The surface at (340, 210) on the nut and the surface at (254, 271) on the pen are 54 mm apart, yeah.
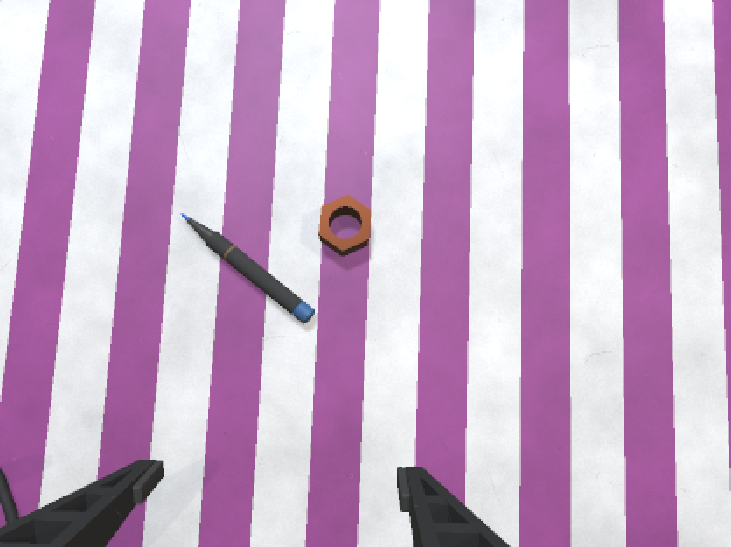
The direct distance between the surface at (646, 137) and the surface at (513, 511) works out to 212 mm.
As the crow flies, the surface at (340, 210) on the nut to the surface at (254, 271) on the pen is 54 mm.
